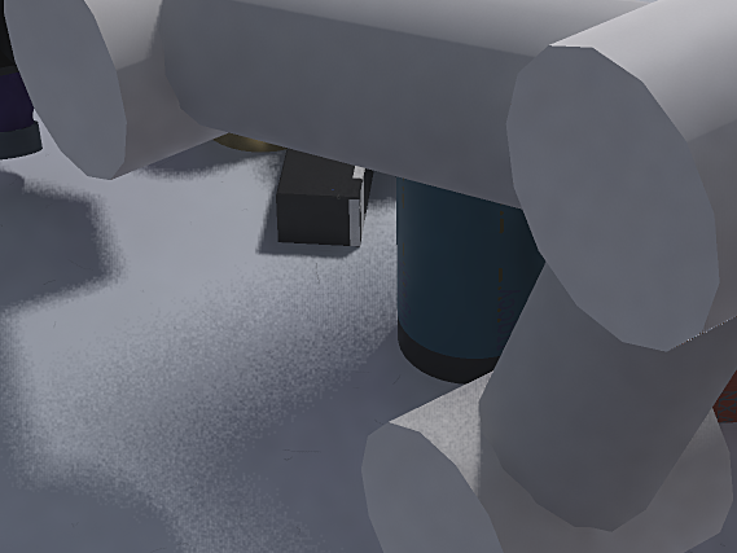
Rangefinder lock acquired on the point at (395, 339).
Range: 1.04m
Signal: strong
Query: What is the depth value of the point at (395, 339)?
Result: 1.04m
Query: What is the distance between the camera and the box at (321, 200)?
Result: about 1.08m
